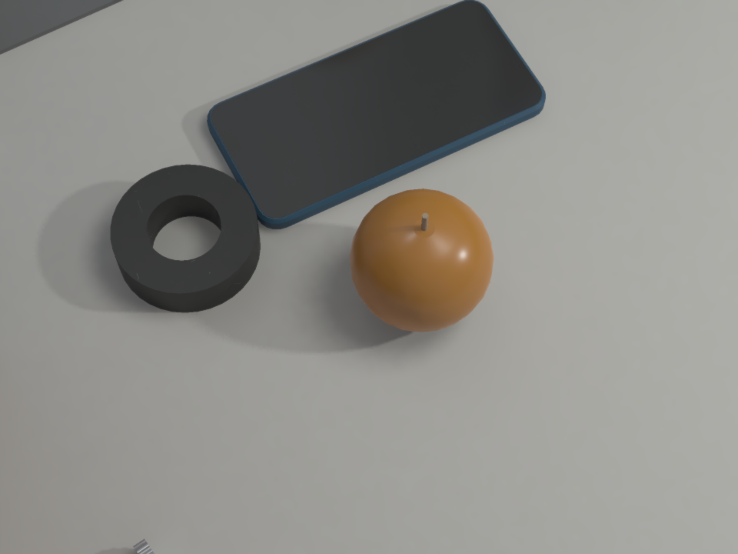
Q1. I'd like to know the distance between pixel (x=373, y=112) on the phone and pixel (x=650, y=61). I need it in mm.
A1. ~137 millimeters

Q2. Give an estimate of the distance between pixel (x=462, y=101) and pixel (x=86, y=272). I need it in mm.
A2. ~187 millimeters

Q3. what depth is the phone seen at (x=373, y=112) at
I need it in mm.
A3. ~600 millimeters

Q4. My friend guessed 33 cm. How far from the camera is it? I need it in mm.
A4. ~600 millimeters

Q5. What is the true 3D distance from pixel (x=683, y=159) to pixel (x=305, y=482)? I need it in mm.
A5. ~229 millimeters

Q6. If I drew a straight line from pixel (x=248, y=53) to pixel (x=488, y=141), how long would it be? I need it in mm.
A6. ~123 millimeters

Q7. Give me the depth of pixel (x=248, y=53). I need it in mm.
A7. ~625 millimeters

